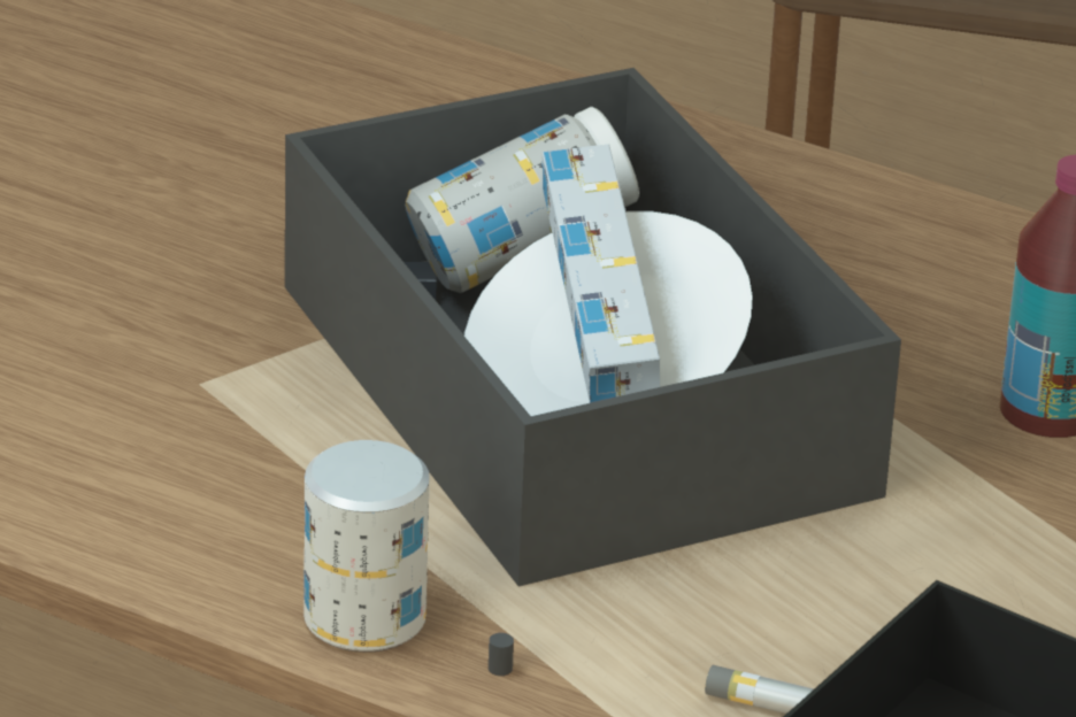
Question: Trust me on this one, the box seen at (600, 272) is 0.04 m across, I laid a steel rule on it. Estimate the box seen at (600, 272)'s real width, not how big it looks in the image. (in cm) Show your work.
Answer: Real span = 4.0 cm (as stated)
There's nothing to calculate: the width is 4.0 cm.
